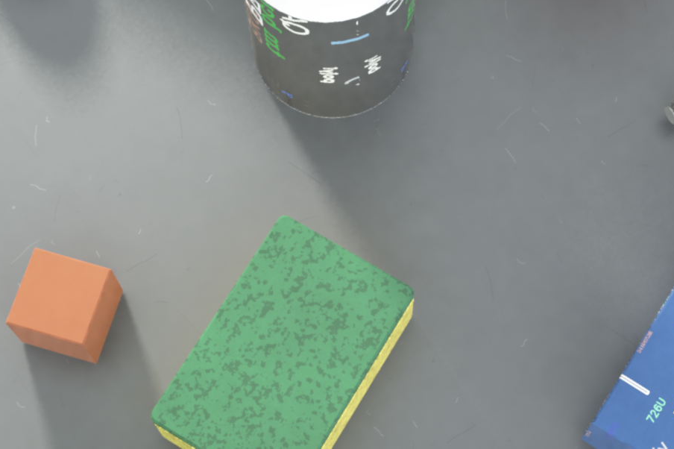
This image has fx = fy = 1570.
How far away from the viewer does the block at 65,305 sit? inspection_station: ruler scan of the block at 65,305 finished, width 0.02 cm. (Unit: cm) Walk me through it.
0.02 cm can't be right, so I'll go by the picture.
True size ~ 4.2 cm
Endpoints: (19, 288), (111, 322)
Apparent size = sqrt((111 - 19)**2 + (322 - 288)**2) = 98 px
Depth = focal length * true size / apparent size = 1570 * 4.2 / 98 = 67.3 cm
